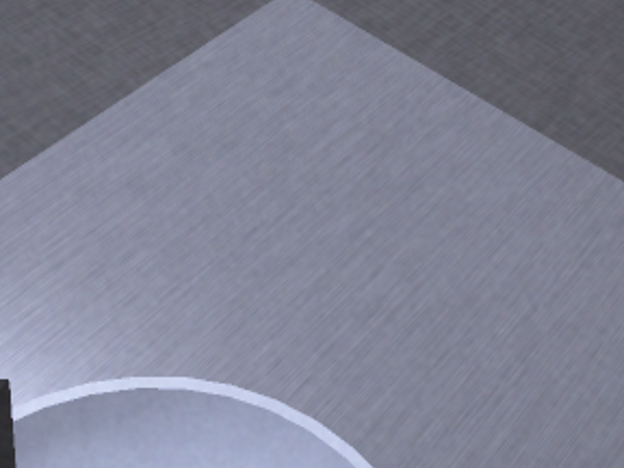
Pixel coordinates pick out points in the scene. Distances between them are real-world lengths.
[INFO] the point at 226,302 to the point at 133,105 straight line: 0.083 meters
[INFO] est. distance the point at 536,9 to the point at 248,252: 0.162 meters
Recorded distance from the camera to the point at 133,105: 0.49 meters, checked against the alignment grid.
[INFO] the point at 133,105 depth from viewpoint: 0.49 meters
